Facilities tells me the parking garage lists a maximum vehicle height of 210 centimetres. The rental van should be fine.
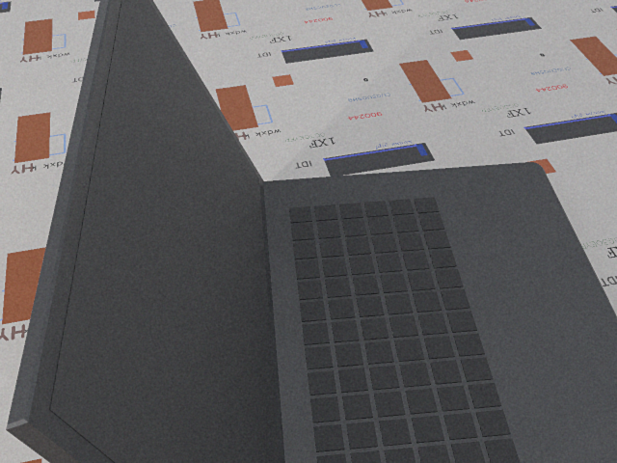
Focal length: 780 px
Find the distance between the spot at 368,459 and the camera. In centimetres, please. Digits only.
43

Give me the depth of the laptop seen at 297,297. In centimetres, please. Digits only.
51.9

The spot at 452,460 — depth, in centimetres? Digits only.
43

